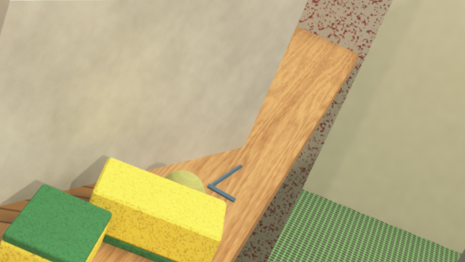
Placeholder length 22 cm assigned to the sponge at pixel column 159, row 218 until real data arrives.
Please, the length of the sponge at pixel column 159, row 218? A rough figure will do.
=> 10 cm
